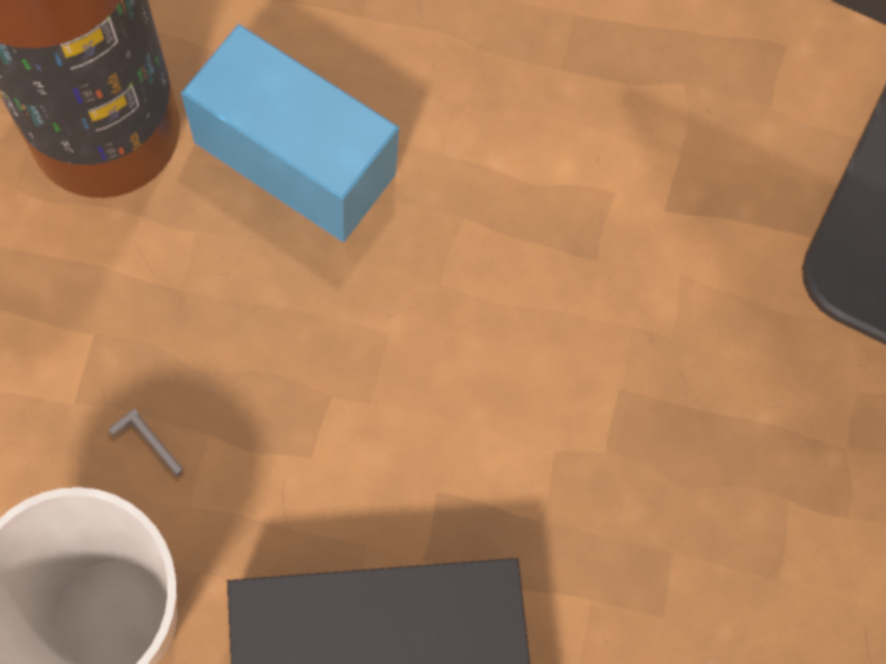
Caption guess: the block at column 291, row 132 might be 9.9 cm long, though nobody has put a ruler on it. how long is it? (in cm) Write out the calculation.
Distance: about 64.1 cm
Endpoints: (199, 70), (381, 191)
Size in the image = sqrt((381 - 199)^2 + (191 - 70)^2) = 219 px
Focal length: about 1360 px
Actual size = distance * size in the image / focal length = 64.1 * 219 / 1360 = 10.3 cm
